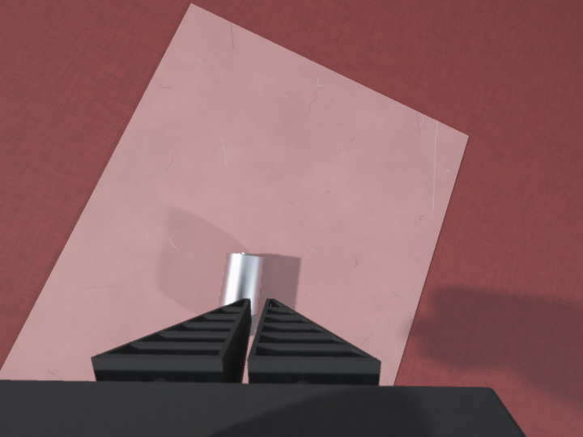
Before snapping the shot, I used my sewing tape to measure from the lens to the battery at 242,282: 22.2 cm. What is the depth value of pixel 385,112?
about 28.8 cm
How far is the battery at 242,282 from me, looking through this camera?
22.2 cm
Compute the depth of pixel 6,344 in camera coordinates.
about 22 cm
